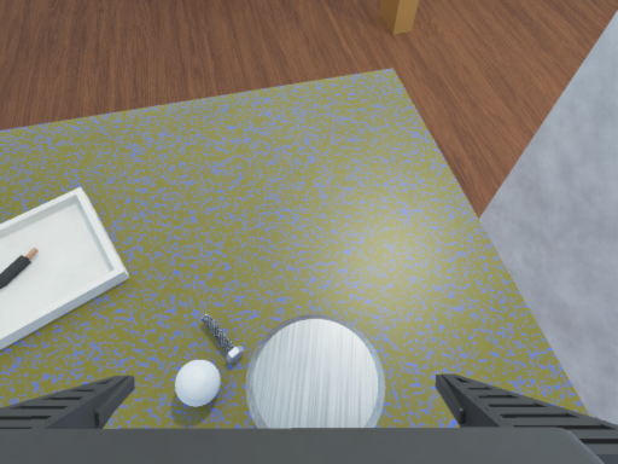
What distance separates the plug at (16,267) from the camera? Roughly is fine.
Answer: 34 cm.
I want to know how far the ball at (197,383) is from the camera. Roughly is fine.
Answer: 27 cm.
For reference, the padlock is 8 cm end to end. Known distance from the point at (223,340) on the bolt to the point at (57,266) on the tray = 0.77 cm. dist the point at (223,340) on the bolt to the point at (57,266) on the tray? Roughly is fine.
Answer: I think there's been a mix-up: it looks like 17 cm, not 0.77 cm.
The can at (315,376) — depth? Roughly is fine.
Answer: 18 cm.
